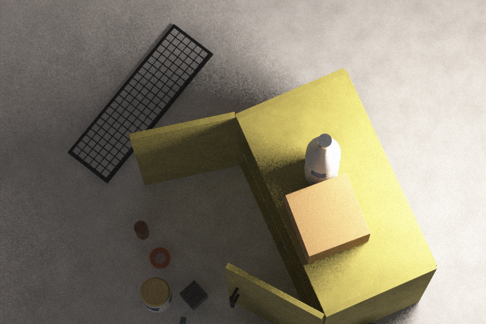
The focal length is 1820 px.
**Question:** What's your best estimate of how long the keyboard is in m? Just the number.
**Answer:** 0.43

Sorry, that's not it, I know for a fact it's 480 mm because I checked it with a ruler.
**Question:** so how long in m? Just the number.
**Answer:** 0.48

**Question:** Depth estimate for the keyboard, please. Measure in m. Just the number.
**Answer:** 5.15

